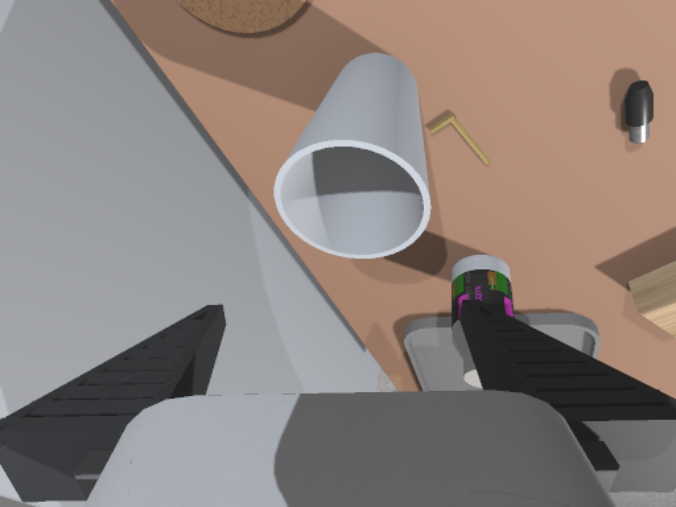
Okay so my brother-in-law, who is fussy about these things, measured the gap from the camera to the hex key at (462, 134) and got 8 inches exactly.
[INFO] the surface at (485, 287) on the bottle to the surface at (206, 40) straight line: 8 inches
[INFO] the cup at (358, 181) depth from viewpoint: 7 inches
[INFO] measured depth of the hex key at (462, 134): 8 inches
